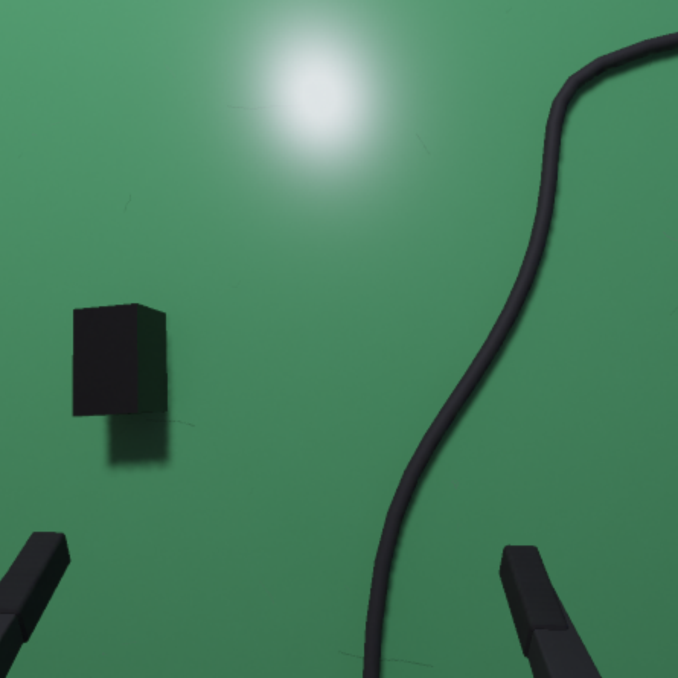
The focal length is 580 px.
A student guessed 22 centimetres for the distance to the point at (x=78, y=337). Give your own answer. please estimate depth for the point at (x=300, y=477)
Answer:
Around 21.2 centimetres.
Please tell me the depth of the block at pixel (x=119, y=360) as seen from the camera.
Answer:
It's roughly 20.1 centimetres from the lens.
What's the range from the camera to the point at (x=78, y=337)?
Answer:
Depth: 20.4 centimetres.
